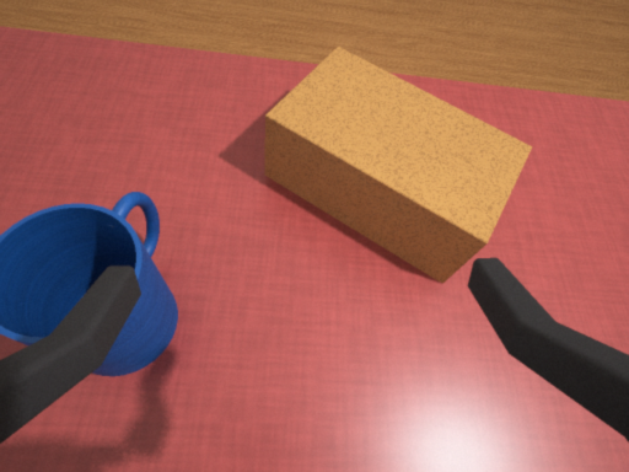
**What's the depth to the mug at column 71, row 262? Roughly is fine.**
roughly 0.28 meters

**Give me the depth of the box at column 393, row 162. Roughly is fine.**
roughly 0.31 meters

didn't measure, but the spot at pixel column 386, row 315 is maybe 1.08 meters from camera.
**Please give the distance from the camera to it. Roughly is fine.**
roughly 0.34 meters

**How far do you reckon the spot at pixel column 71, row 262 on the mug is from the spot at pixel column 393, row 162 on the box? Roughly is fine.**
roughly 0.25 meters

